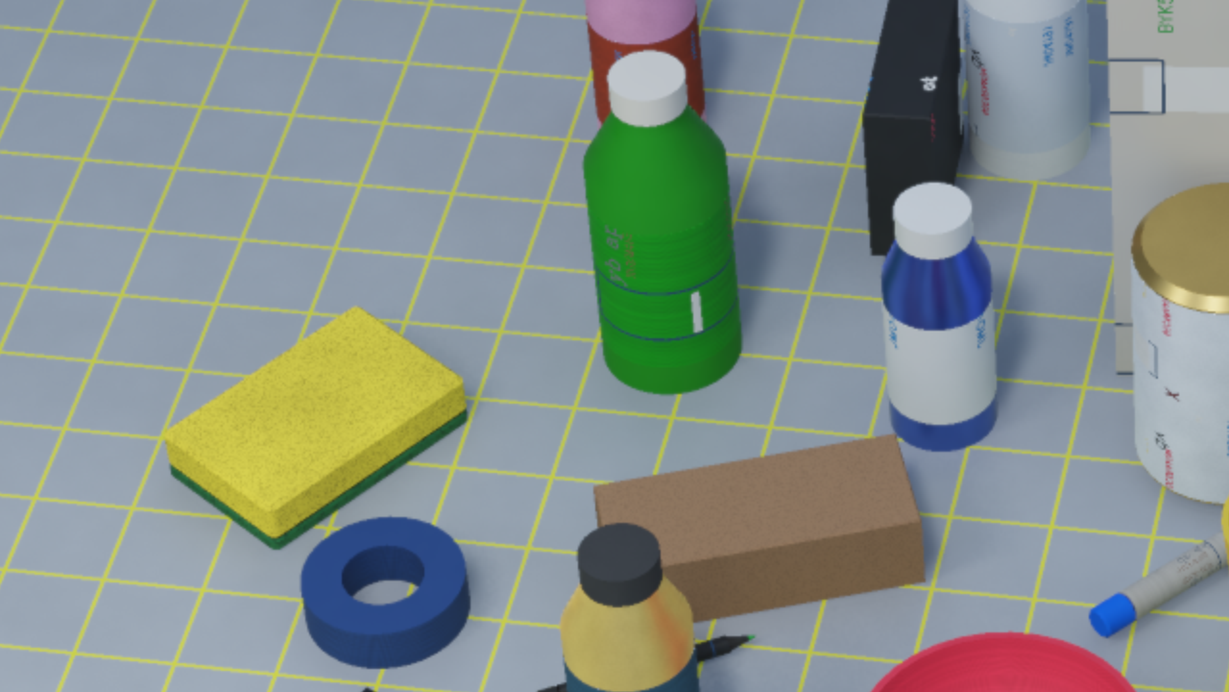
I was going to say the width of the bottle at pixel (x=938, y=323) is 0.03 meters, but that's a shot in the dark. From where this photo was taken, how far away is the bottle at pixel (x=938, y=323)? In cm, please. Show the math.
Actual span ≈ 4.2 cm
Endpoints: (885, 319), (992, 314)
Apparent span = sqrt((992 - 885)^2 + (319 - 314)^2) = 107 px
Focal length ≈ 5640 px
Depth = focal length * actual span / apparent span = 5640 * 4.2 / 107 = 221.4 cm
